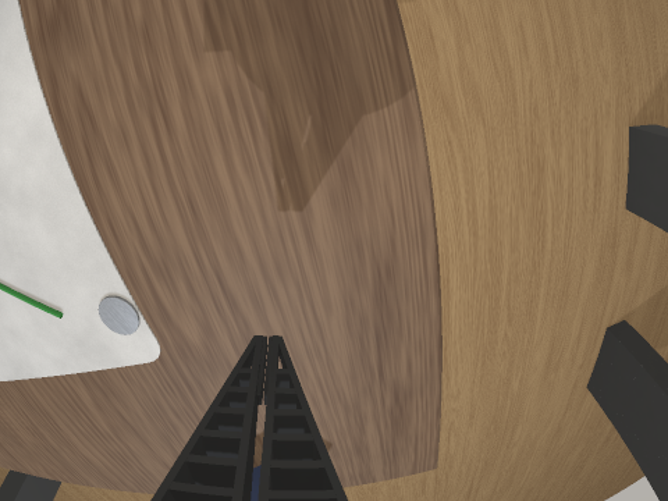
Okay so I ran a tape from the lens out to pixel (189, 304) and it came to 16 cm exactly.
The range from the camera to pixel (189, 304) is 16 cm.
